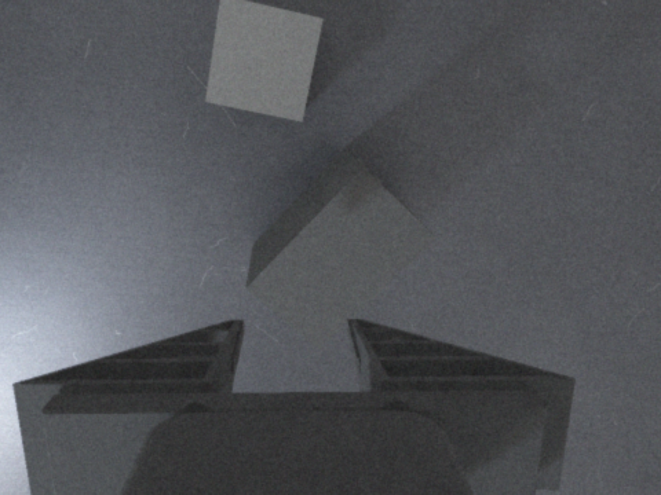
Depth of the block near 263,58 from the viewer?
16.4 cm.

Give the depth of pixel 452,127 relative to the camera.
21 cm.

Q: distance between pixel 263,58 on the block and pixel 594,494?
27.1 cm.

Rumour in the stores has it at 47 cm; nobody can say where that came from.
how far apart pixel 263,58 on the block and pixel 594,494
27.1 cm.

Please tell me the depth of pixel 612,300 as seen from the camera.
24.1 cm.

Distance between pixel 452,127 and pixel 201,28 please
10.4 cm.

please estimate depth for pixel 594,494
27.7 cm.

